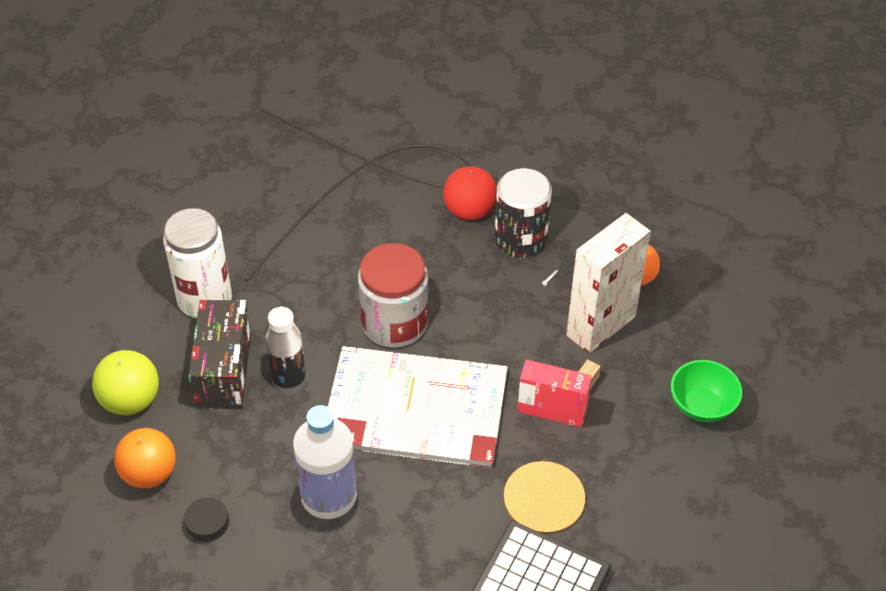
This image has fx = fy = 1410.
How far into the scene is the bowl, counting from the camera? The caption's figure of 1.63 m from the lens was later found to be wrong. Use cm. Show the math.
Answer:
Physical span ≈ 8.7 cm
Edge pixels: (672, 391), (741, 391)
Span in the image = 741 − 672 = 69 px
Depth = focal length × physical span ÷ span in the image = 1410 × 8.7 ÷ 69 = 177.8 cm
